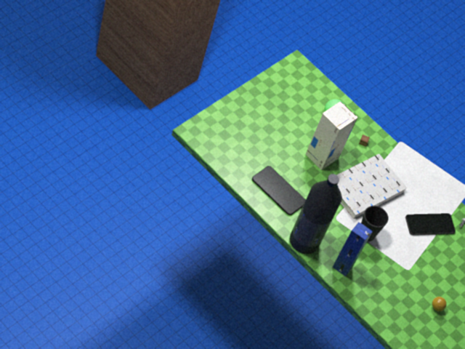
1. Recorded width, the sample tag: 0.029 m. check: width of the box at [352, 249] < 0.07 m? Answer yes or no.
yes
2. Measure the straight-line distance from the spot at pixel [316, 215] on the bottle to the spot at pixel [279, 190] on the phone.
0.27 m
